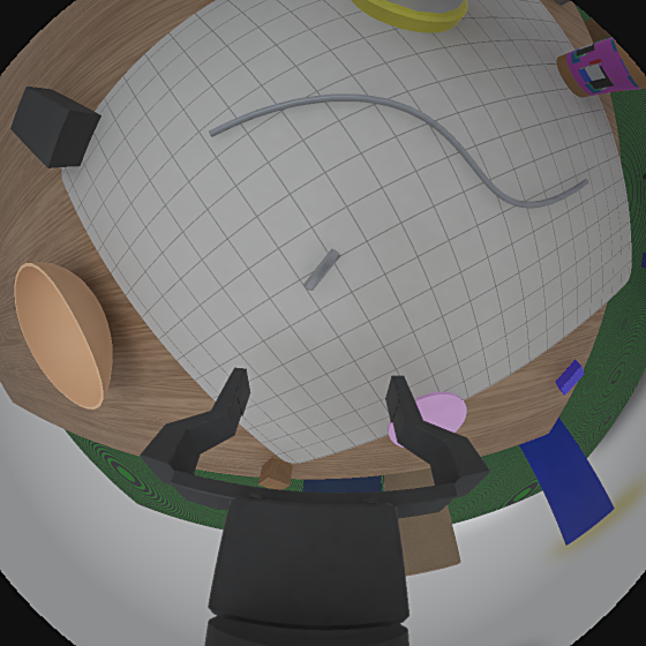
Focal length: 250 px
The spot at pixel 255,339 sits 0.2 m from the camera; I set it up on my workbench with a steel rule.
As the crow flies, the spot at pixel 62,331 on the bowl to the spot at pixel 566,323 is 0.581 m.
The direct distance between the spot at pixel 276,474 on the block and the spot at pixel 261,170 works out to 0.306 m.
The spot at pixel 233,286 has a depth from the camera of 0.18 m.
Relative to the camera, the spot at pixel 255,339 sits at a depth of 0.2 m.
